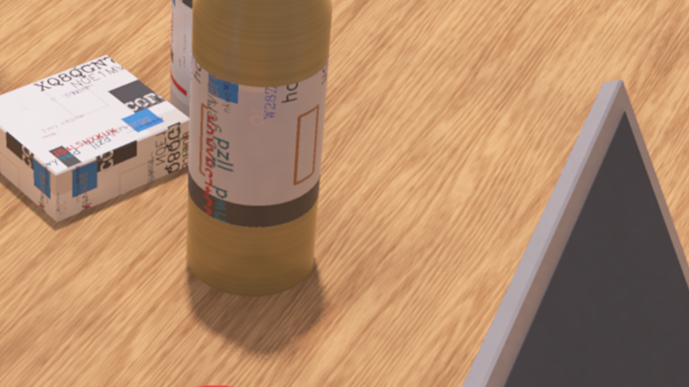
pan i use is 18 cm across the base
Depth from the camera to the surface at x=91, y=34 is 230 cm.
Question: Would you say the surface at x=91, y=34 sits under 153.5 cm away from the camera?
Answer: No.

